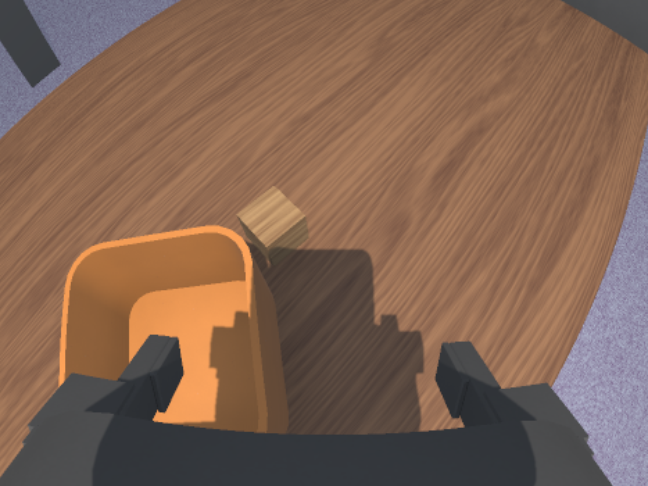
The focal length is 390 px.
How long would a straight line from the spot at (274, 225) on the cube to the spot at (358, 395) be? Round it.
I get 11 centimetres.
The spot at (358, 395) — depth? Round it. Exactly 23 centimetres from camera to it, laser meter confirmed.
The stated value is 23 centimetres.
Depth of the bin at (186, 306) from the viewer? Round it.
The depth is 25 centimetres.
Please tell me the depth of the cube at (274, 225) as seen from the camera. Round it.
Depth: 25 centimetres.
